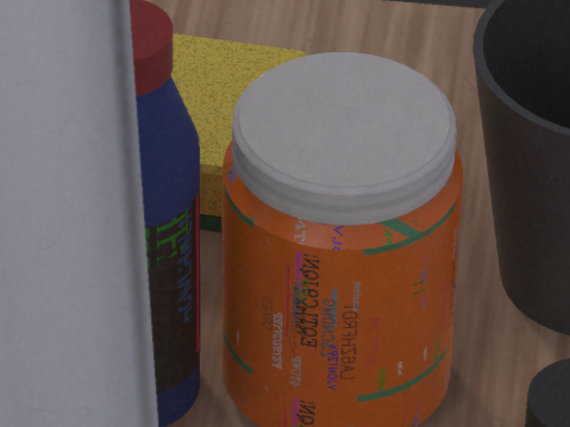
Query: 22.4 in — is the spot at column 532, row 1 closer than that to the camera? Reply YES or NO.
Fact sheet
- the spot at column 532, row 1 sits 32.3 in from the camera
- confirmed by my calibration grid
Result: NO
